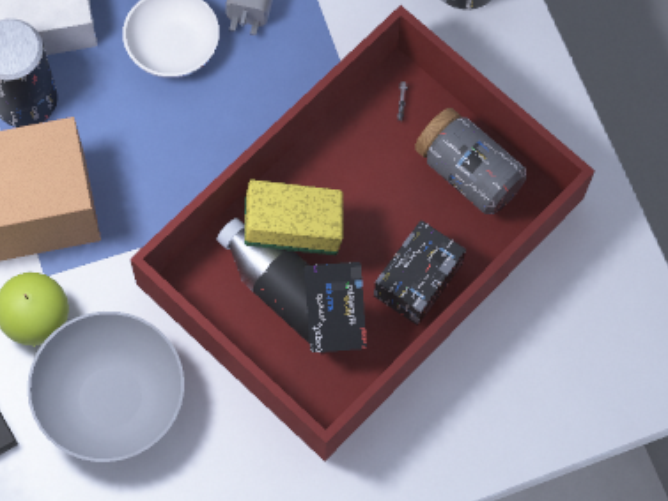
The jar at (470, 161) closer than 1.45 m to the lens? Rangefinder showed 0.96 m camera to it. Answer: Yes
